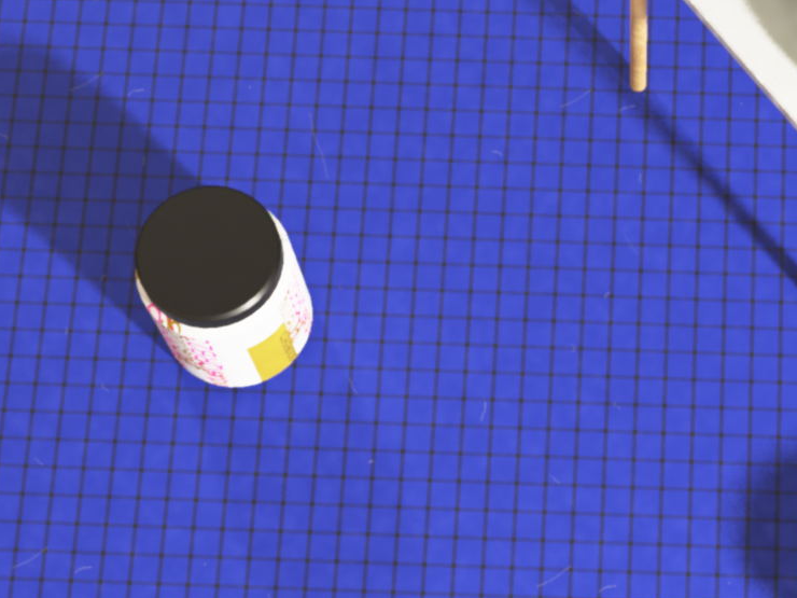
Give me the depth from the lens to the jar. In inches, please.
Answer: 45.7 inches.
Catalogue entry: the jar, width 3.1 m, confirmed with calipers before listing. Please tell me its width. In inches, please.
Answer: It looks closer to 3.1 inches, so I'd double-check that 3.1 m.
